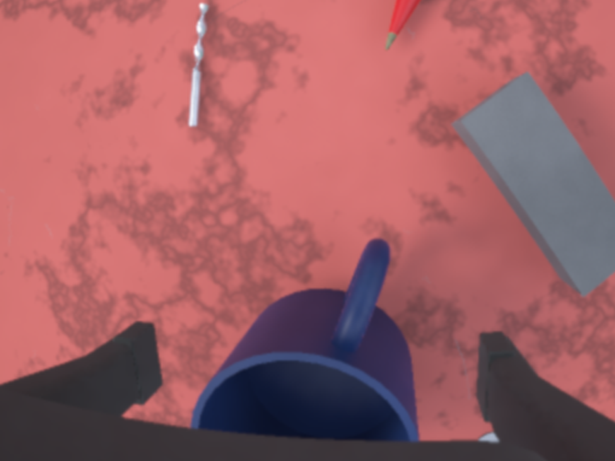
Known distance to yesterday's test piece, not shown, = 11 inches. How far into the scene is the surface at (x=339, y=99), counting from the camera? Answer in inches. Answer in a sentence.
Measured from the camera, the surface at (x=339, y=99) is 9 inches away.
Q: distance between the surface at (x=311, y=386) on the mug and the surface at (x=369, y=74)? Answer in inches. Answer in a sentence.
A string stretched from the surface at (x=311, y=386) on the mug to the surface at (x=369, y=74) would measure 6 inches.
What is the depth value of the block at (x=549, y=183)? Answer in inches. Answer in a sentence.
The camera sees the block at (x=549, y=183) at a depth of 7 inches.
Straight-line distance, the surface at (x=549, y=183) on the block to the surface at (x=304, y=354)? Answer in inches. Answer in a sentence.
The vector from the surface at (x=549, y=183) on the block to the surface at (x=304, y=354) has a length of 4 inches.
